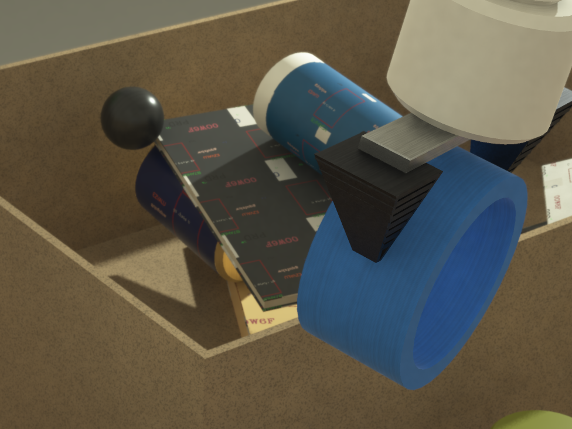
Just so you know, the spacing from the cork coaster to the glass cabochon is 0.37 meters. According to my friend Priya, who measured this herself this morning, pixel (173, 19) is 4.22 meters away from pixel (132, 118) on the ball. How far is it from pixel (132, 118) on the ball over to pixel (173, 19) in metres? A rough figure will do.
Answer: 4.22
